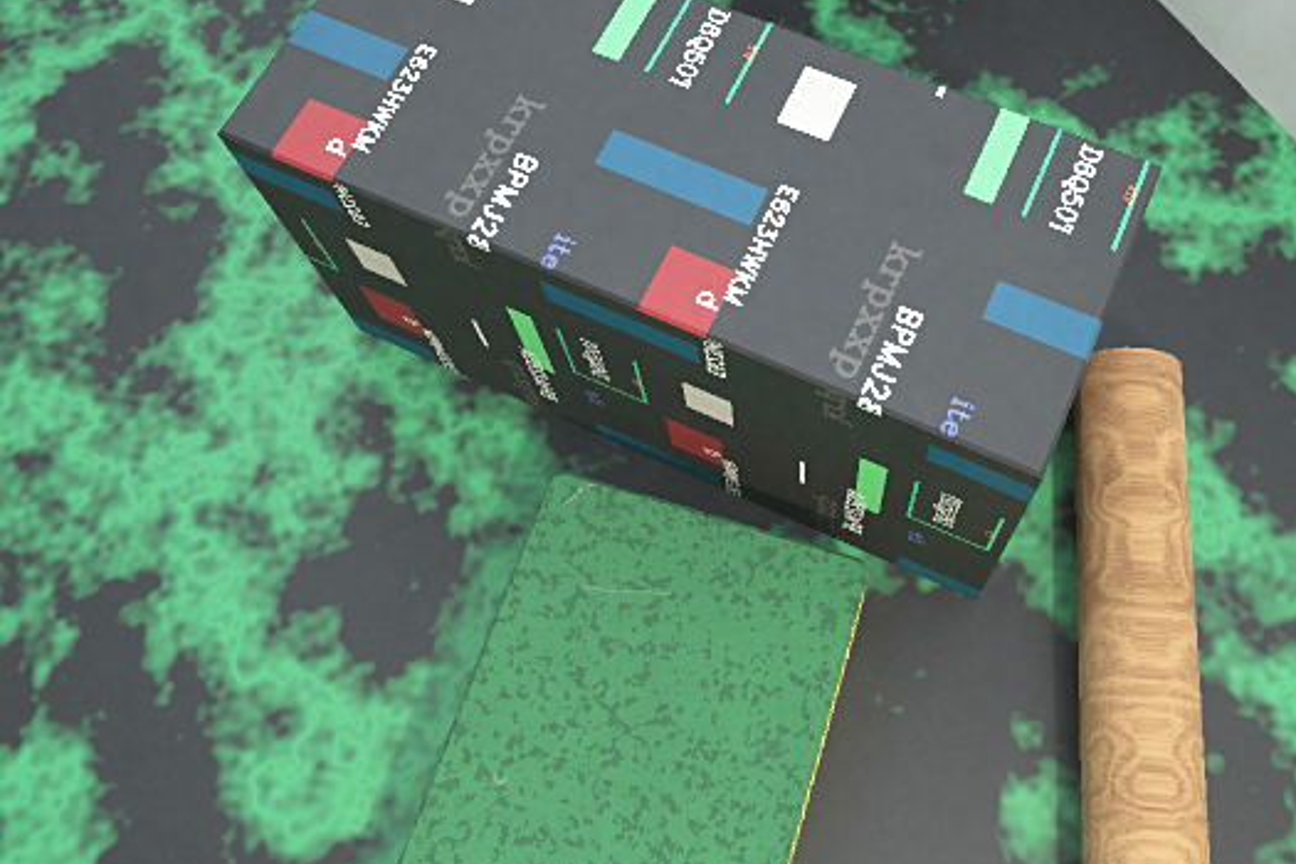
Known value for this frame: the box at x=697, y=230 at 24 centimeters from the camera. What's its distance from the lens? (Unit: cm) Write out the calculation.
Depth = 24.0 cm (given)
There's nothing to calculate: the depth is 24.0 cm.
